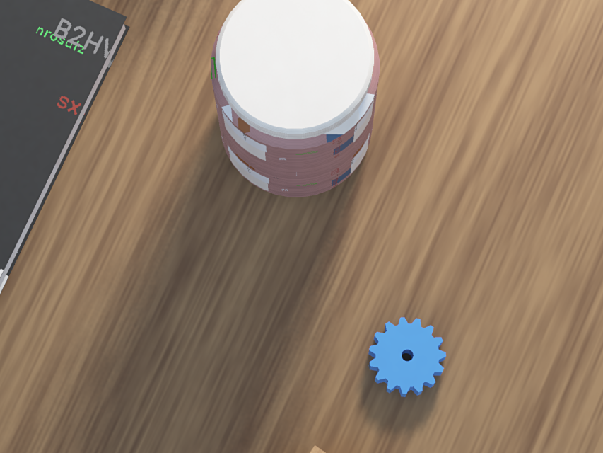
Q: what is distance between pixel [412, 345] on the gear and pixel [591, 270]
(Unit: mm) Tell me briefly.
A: Going straight from pixel [412, 345] on the gear to pixel [591, 270] covers 105 millimeters.
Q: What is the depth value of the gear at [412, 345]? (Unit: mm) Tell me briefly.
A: In camera coordinates, the gear at [412, 345] has a depth of 1124 millimeters.
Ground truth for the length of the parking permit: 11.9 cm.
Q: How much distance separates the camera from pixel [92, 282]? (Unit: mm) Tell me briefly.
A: The depth of pixel [92, 282] is 1146 millimeters.
